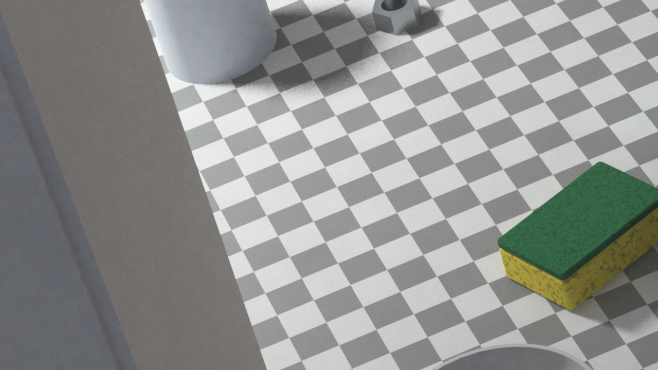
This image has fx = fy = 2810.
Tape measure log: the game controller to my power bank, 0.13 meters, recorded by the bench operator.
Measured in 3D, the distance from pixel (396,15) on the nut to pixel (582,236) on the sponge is 0.3 meters.
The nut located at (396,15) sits 2.1 meters from the camera.
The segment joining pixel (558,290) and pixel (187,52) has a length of 0.4 meters.
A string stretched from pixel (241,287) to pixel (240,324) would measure 0.4 meters.
